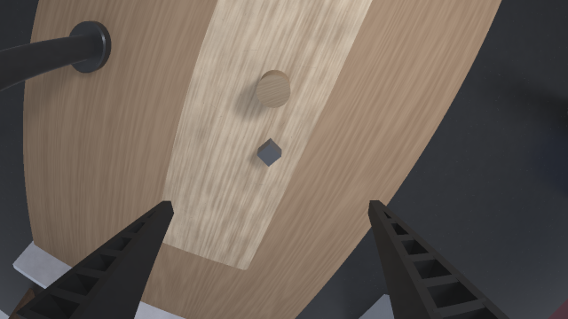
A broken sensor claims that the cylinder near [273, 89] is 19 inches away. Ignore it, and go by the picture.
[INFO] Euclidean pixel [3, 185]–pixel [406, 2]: 98.8 inches
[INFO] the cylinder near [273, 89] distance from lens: 14.8 inches
